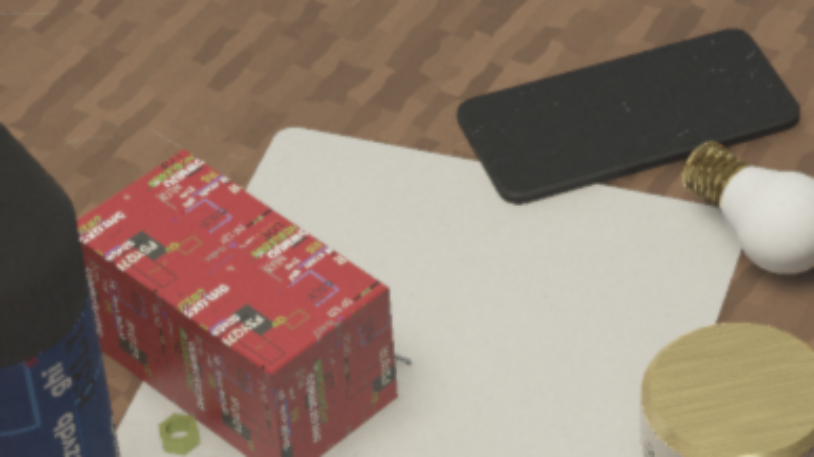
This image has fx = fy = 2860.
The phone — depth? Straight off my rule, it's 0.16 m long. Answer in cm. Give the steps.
Real span = 16.0 cm (from the question)
Endpoints: (477, 156), (777, 75)
Span in the image = sqrt((777 - 477)**2 + (156 - 75)**2) = 311 px
Depth = focal length * real span / span in the image = 2860 * 16.0 / 311 = 147.1 cm
